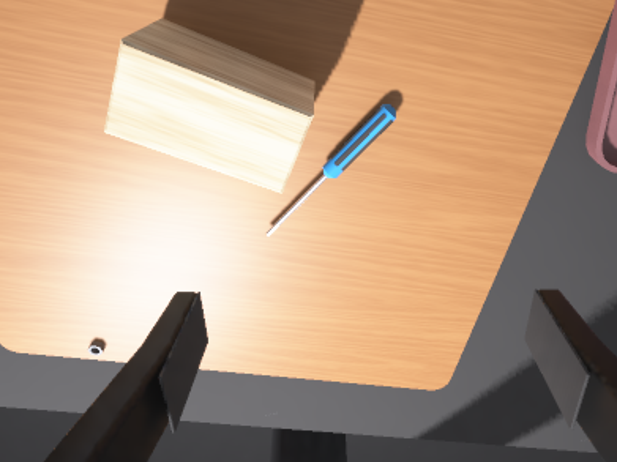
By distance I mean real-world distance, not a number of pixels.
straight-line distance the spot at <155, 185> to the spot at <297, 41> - 123 millimeters
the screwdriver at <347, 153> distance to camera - 272 millimeters
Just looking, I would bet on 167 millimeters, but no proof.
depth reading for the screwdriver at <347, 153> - 272 millimeters
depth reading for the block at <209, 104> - 208 millimeters
